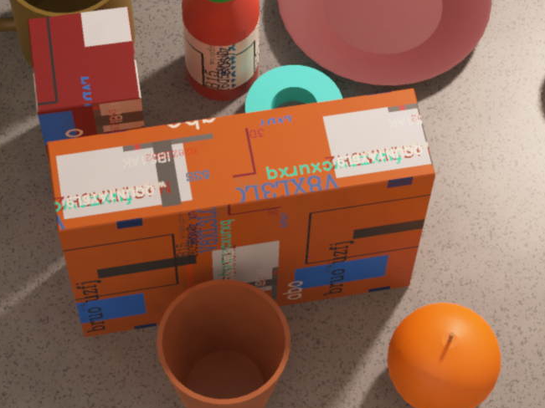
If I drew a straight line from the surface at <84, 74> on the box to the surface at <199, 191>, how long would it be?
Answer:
Approximately 12.5 centimetres.
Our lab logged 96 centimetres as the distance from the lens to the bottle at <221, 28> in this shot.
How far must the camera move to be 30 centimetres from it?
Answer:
That would be 66 centimetres.
